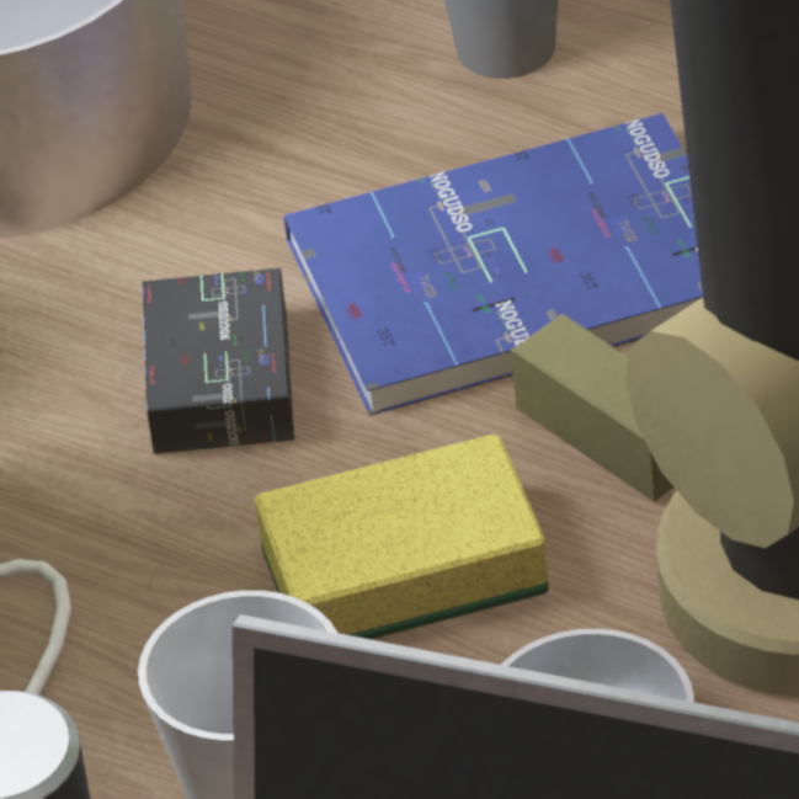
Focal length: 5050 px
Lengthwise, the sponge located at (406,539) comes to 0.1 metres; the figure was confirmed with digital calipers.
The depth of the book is 2.03 metres.
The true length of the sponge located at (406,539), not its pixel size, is 0.1 metres.
